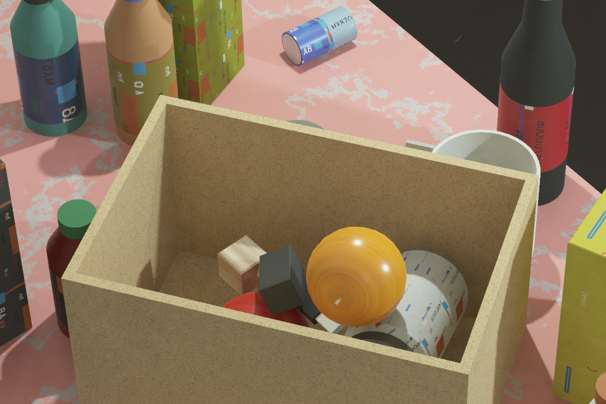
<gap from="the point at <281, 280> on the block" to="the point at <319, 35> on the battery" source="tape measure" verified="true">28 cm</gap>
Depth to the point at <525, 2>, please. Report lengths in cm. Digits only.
123

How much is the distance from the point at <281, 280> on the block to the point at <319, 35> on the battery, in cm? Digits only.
28

